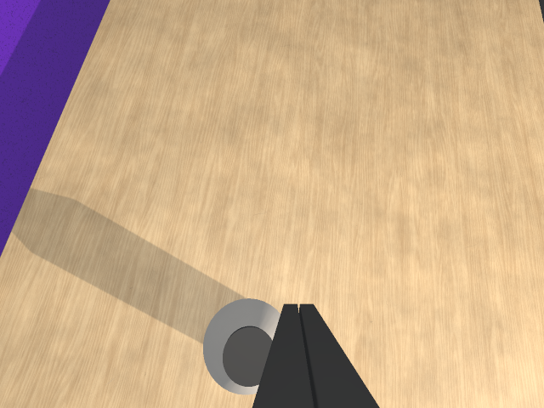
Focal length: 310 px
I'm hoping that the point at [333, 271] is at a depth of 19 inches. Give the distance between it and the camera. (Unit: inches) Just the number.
15.2
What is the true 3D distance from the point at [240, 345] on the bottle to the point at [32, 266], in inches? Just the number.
12.5
